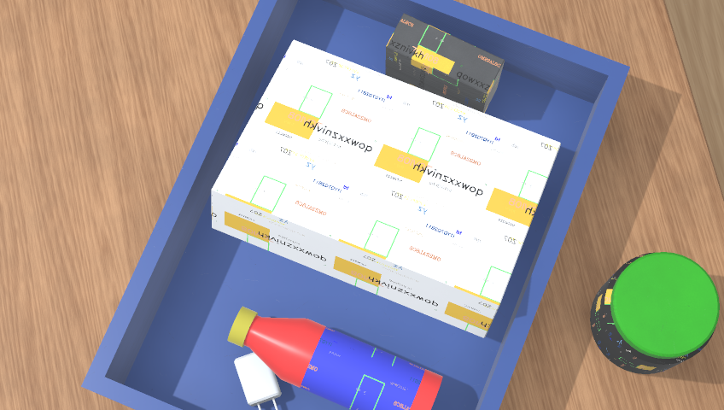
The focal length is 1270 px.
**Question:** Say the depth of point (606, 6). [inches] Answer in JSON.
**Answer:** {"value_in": 43.8}

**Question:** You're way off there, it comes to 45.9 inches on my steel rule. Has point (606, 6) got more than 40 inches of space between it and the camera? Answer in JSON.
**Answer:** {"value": true}

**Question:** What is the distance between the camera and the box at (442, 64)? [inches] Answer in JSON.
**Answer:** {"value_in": 42.2}

